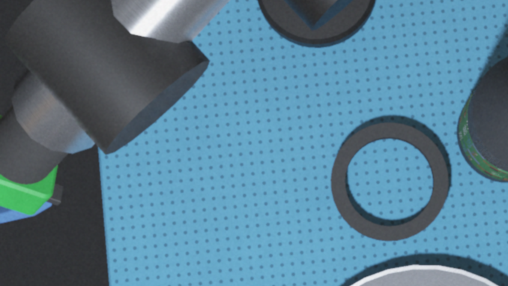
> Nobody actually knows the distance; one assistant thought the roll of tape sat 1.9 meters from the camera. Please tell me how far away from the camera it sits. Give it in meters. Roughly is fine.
Maybe 1.6 meters.
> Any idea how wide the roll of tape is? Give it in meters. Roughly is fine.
Around 0.1 meters, I'd say.
